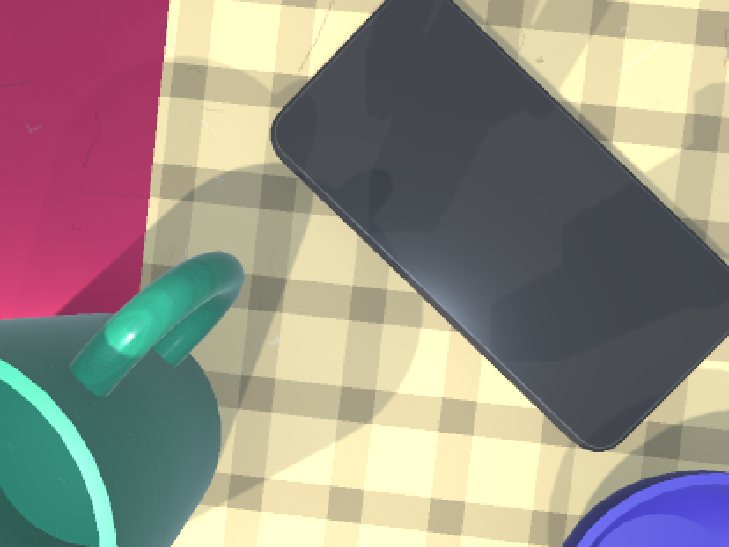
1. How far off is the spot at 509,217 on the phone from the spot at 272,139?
about 7.9cm
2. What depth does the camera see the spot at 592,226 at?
about 22.7cm
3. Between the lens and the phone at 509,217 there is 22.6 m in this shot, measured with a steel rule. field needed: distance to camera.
That 22.6 m doesn't fit this picture. I'd estimate 22.6cm.
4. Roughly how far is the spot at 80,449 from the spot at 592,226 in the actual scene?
about 16.9cm
